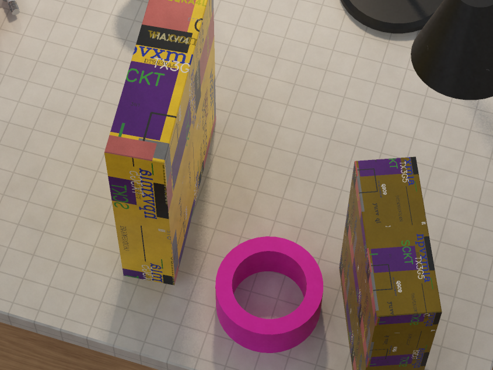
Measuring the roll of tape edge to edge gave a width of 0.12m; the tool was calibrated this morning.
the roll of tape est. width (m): 0.12
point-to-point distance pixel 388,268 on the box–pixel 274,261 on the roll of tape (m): 0.27
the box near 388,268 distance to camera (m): 1.4
